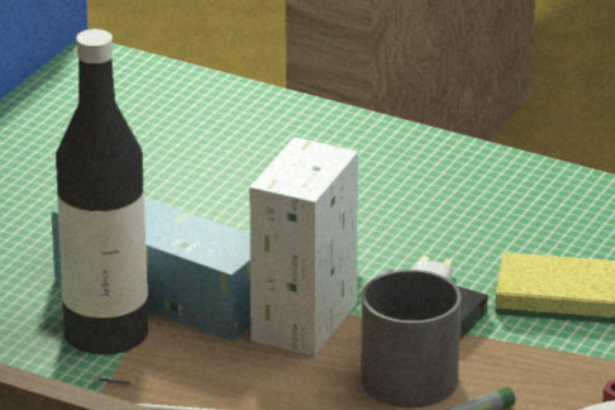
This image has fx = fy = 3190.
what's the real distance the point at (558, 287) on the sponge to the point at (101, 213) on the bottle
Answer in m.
0.43 m

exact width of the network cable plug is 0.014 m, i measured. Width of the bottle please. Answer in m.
0.07 m

